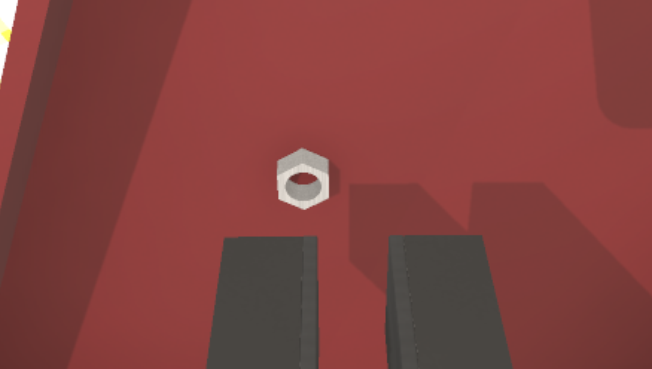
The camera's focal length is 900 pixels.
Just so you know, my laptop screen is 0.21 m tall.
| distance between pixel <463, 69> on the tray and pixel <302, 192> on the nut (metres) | 0.04 |
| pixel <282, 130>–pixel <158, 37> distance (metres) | 0.03 |
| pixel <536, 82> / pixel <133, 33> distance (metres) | 0.07 |
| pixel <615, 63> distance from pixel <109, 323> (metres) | 0.12 |
